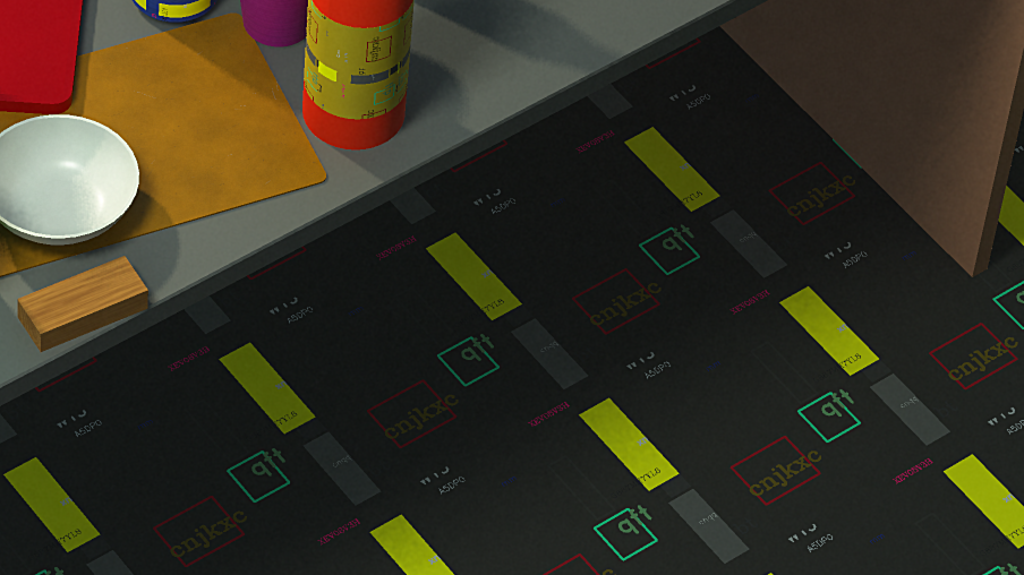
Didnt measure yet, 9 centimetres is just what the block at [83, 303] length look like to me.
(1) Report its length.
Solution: around 10 centimetres
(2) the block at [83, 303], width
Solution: around 5 centimetres
